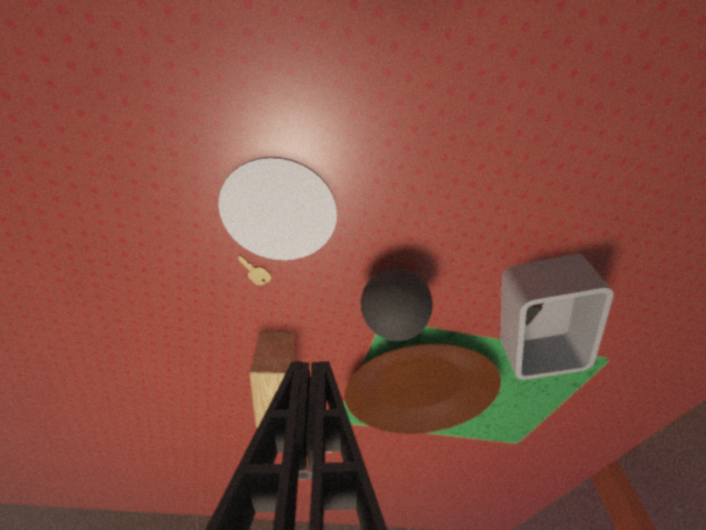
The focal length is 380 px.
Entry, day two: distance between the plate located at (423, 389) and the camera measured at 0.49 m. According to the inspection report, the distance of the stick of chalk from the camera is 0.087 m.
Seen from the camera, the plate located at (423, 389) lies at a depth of 0.49 m.
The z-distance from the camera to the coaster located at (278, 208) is 0.317 m.
